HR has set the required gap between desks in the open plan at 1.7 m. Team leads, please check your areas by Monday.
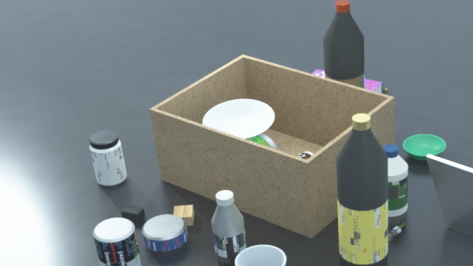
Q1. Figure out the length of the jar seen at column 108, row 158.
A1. ~0.12 m

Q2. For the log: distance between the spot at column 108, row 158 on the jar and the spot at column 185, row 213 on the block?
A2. ~0.23 m

